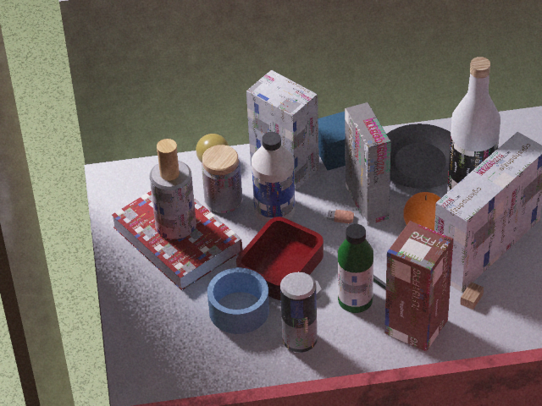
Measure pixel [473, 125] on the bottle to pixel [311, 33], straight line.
It's about 61 centimeters.
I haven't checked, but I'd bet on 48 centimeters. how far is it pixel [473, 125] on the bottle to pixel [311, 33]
Estimated: 61 centimeters.
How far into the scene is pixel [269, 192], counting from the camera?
272 centimeters.
